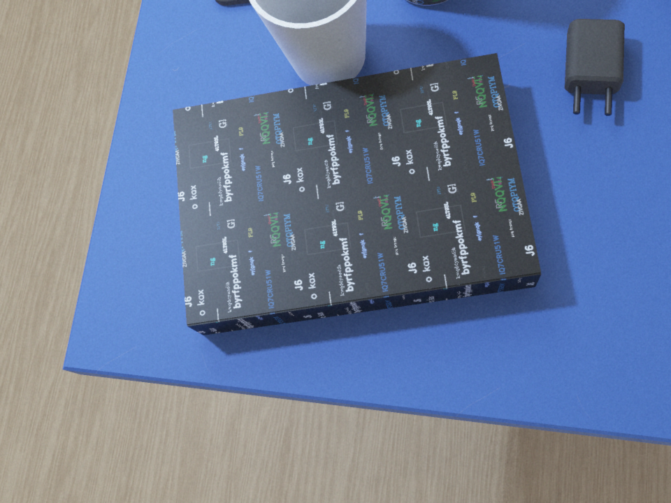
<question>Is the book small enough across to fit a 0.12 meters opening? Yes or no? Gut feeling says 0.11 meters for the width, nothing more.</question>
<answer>No.</answer>
